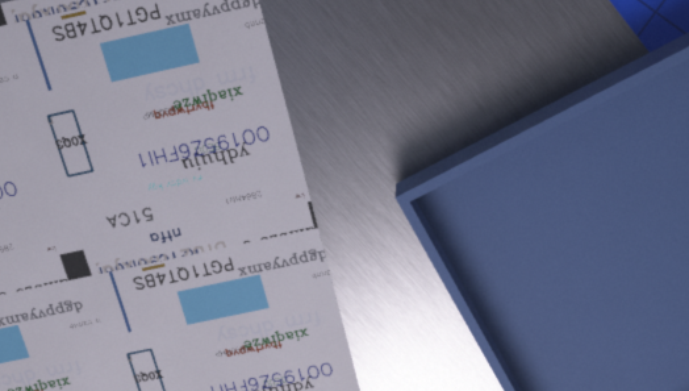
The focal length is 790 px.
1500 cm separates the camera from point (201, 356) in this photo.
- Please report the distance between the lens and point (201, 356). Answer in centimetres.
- I think there's been a mix-up: it looks like 41 cm, not 1500 cm.
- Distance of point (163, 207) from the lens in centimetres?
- Depth: 39 cm.
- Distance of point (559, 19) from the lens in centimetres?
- Roughly 34 cm.
